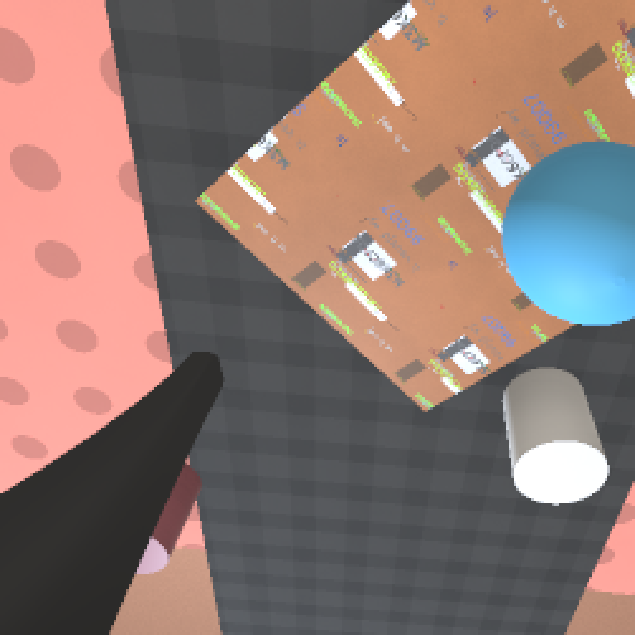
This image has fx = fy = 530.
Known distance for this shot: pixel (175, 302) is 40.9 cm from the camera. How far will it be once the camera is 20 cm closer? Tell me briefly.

Going by the figure you gave, it's 20.9 cm.

